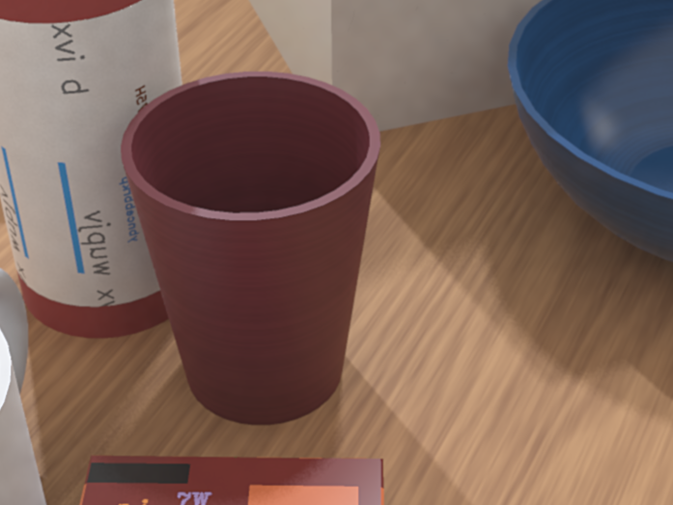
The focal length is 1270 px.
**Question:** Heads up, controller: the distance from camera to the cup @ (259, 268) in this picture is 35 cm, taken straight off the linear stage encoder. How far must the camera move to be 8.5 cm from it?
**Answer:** It works out to 26.5 cm.

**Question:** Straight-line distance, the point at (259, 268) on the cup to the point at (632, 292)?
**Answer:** Straight line: 16.3 cm.

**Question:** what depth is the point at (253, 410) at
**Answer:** That's 39.8 cm.

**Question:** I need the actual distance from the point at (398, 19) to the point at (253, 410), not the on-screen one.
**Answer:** I get 18.1 cm.

